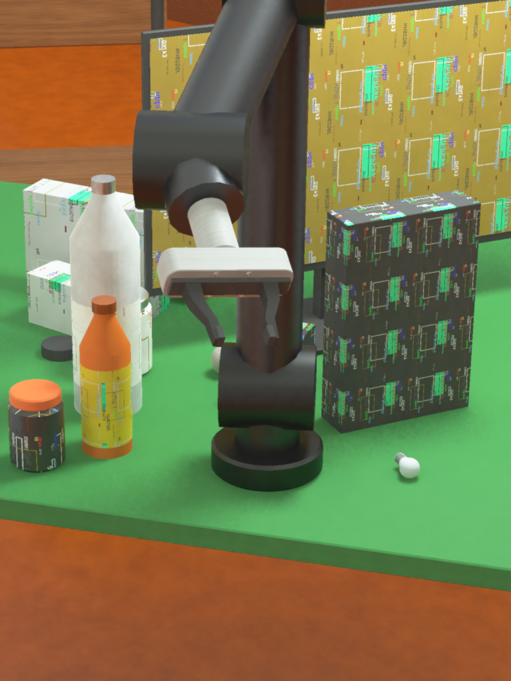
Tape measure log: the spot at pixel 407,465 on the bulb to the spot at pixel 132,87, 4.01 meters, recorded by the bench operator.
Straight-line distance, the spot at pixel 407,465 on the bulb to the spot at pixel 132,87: 4.01 meters.
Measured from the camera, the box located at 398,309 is 2.43 meters away.
